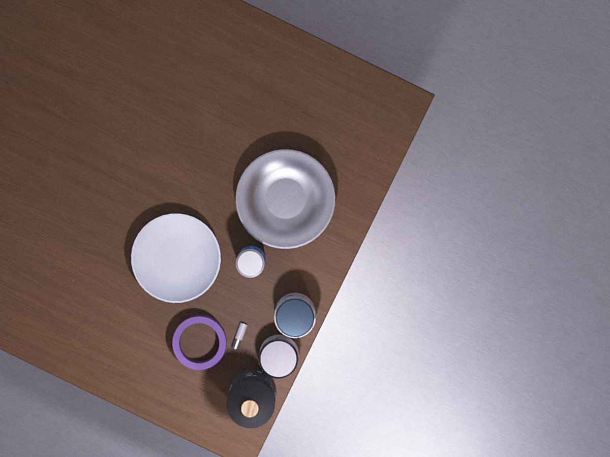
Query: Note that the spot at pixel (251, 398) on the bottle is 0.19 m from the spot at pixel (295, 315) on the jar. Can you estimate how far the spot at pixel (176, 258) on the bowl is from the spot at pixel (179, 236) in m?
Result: Approx. 0.04 m
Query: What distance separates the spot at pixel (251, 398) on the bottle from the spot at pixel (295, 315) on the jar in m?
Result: 0.19 m
